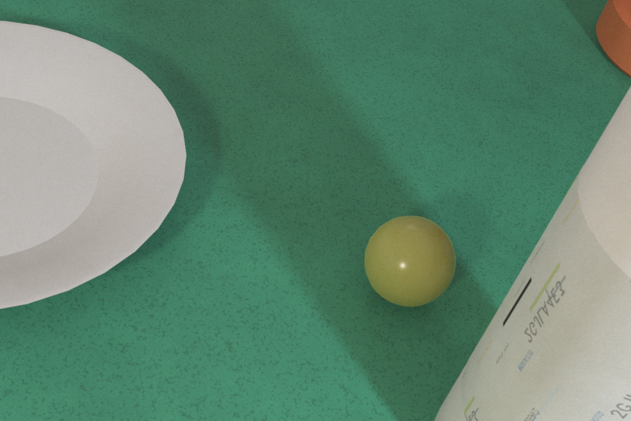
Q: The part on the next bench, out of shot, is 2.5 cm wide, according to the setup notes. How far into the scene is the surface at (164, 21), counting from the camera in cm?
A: roughly 51.3 cm
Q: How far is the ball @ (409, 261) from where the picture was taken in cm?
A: roughly 36.5 cm
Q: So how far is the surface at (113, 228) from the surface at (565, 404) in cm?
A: roughly 21.3 cm
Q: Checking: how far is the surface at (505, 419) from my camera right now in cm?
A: roughly 28.7 cm
